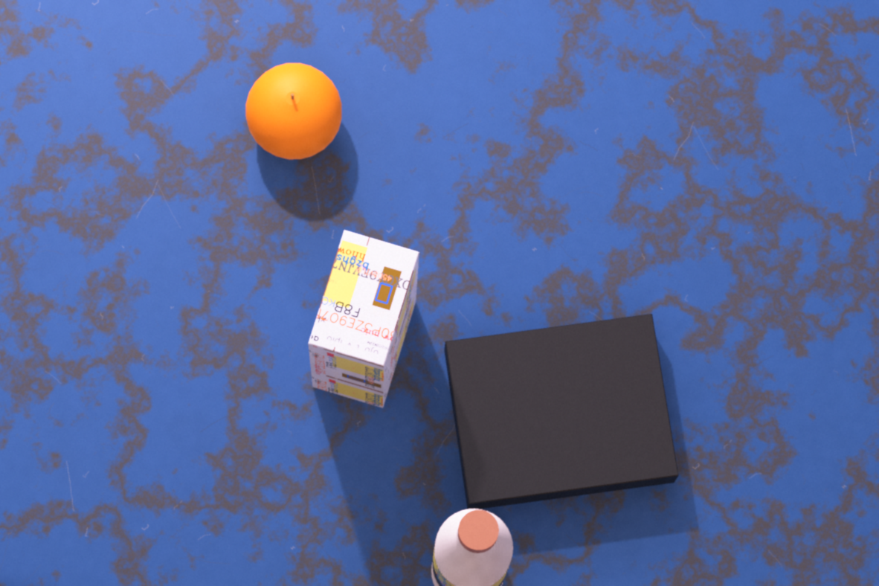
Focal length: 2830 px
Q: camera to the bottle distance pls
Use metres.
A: 2.09 m
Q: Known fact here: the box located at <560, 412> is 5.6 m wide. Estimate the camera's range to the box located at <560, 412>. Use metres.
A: 2.3 m
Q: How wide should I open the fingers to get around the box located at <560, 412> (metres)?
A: About 0.17 m, going by the photo. Is 5.6 m a typo?
